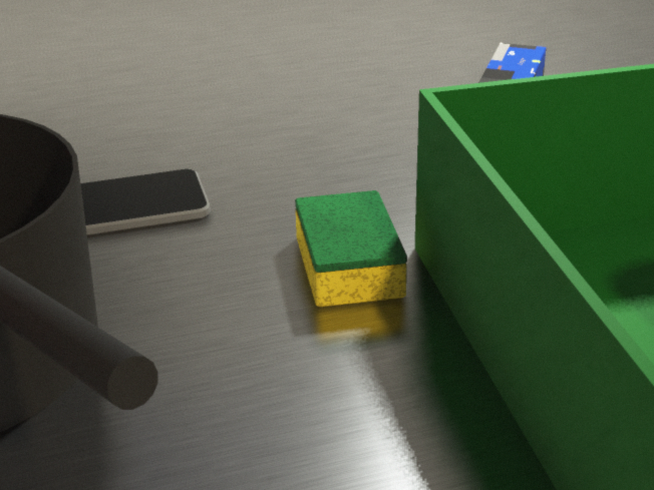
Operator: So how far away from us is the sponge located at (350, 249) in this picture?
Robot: 68.6 cm
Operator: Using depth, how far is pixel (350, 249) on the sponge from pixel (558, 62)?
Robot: 45.2 cm
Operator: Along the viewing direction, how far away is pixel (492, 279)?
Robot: 59.7 cm
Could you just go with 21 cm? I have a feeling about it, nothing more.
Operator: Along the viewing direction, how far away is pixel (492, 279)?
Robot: 59.7 cm
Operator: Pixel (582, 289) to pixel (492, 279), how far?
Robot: 11.5 cm
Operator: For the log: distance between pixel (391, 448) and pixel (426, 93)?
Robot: 23.4 cm
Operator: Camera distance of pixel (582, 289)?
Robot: 48.5 cm
